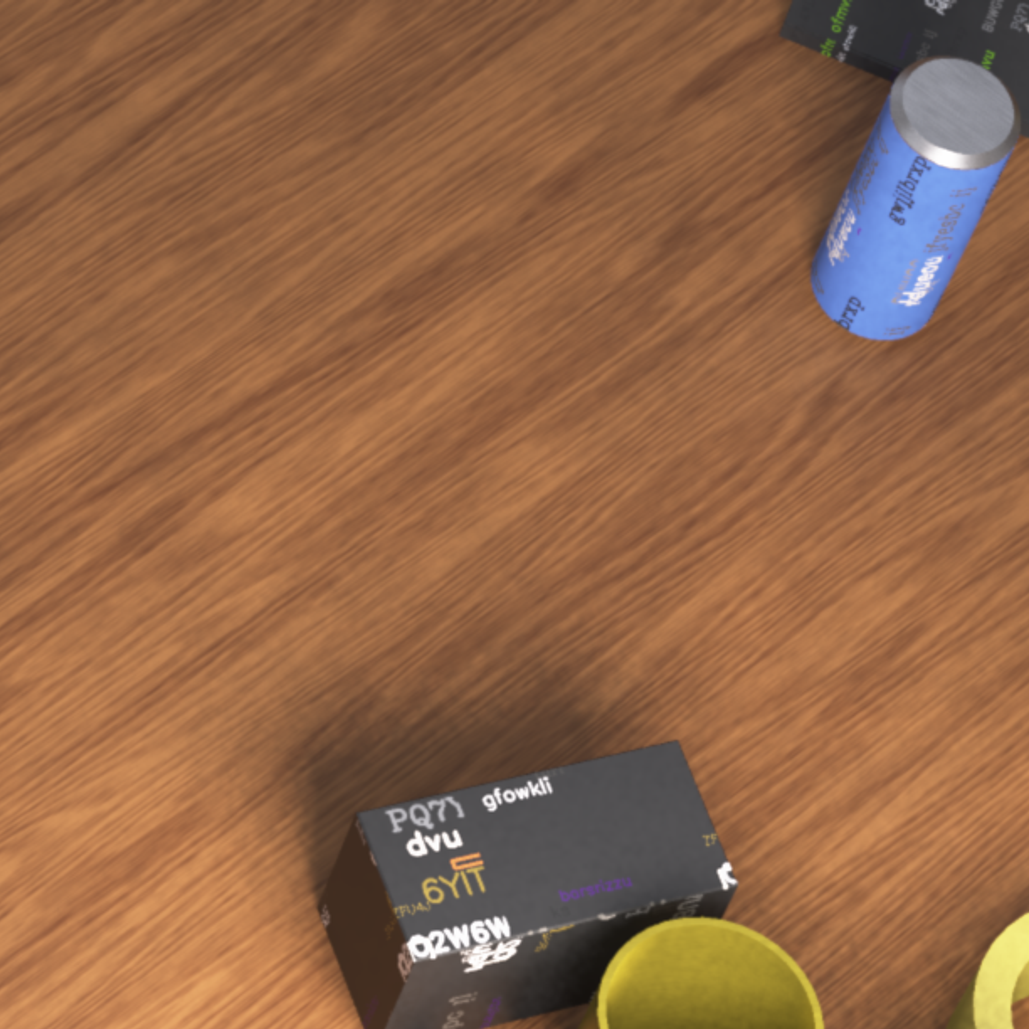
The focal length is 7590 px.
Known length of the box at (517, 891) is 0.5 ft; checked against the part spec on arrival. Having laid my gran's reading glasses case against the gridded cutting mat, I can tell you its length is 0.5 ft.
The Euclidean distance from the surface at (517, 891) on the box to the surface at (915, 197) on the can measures 1.2 ft.
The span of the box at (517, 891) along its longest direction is 0.5 ft.
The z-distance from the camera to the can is 9.9 ft.
